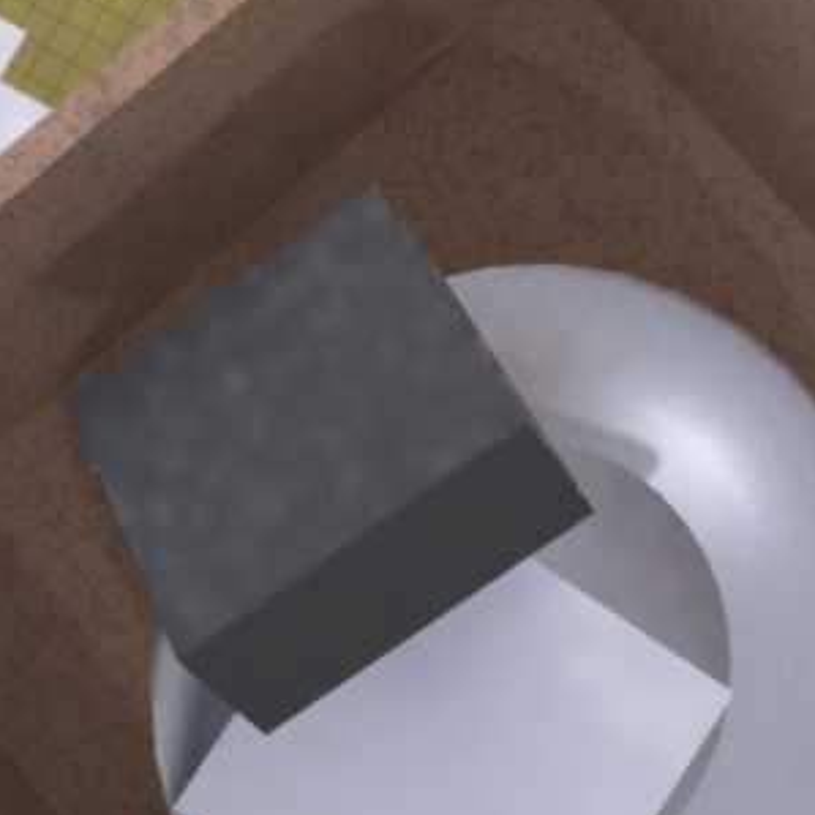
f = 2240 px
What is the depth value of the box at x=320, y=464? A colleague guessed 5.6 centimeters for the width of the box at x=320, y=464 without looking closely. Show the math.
Physical span ≈ 9.2 cm
Endpoints: (143, 580), (488, 346)
Span in the image = √((488 - 143)² + (580 - 346)²) = 417 px
Depth = focal length · physical span / span in the image = 2240 · 9.2 / 417 = 49.4 cm
